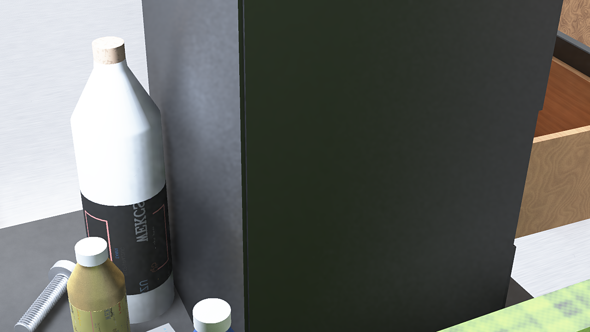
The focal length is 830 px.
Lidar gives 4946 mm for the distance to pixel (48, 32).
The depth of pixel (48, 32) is 4946 mm.
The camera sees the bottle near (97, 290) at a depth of 1098 mm.
